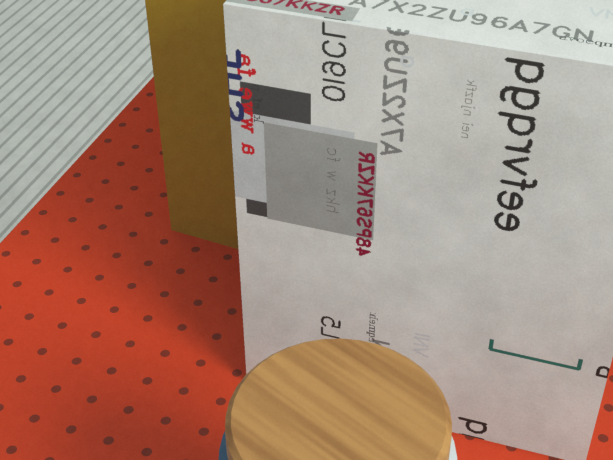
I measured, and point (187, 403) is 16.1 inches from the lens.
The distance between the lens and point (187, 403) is 16.1 inches.
